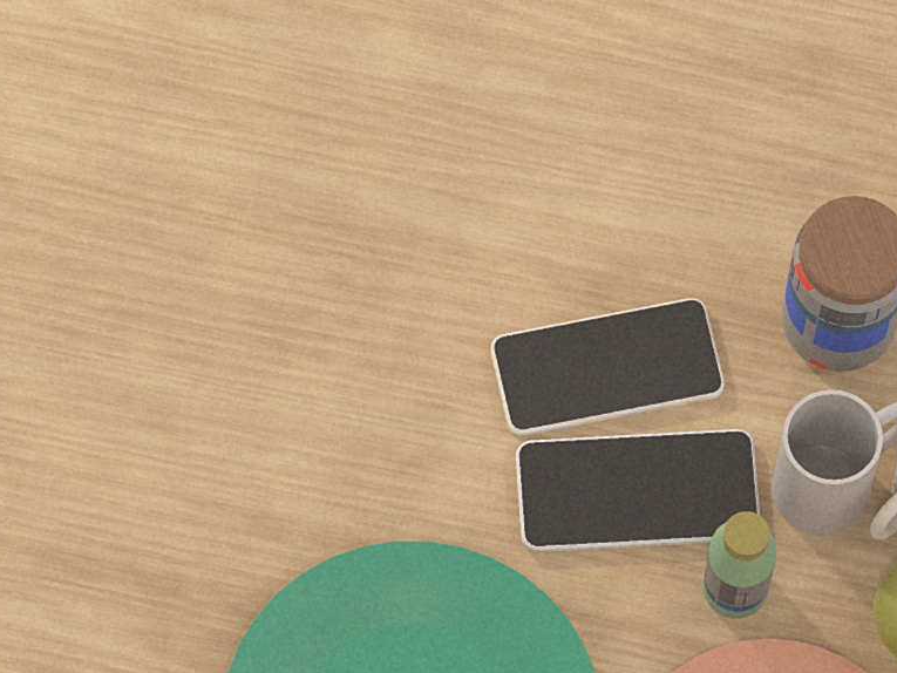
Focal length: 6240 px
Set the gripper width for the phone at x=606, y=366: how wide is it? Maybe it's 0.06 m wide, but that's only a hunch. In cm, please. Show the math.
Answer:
Distance from the camera ≈ 423.1 cm
Edges: (597, 316), (617, 417)
Size in the image = √((617 − 597)² + (417 − 316)²) = 103 px
Physical size = distance from the camera × size in the image / focal length = 423.1 × 103 / 6240 = 7.0 cm
